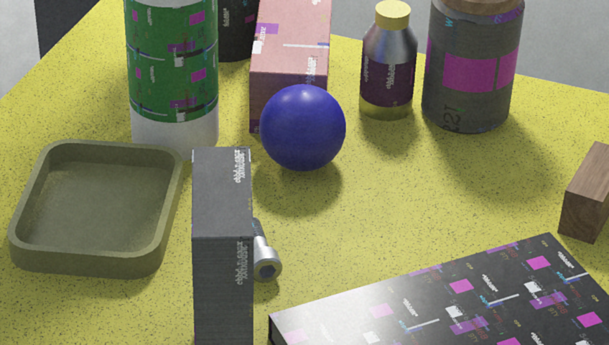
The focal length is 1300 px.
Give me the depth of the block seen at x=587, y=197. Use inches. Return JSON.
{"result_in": 39.8}
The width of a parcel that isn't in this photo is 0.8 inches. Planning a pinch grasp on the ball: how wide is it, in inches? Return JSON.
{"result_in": 2.8}
